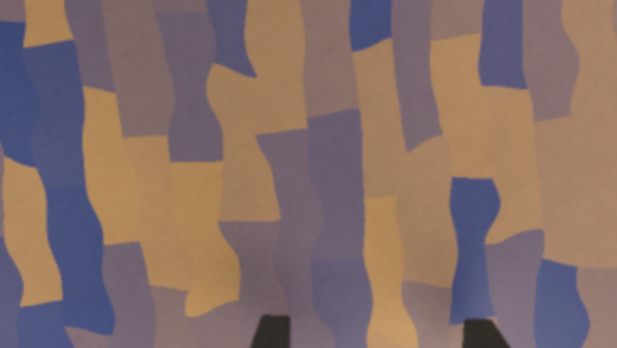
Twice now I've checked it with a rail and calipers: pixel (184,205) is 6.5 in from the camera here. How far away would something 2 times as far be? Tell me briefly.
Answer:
That comes to 13 in.
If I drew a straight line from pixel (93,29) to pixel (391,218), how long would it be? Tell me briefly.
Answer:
The straight-line distance between pixel (93,29) and pixel (391,218) is 3.6 in.
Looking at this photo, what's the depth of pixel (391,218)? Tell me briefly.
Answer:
In camera coordinates, pixel (391,218) has a depth of 6.4 in.
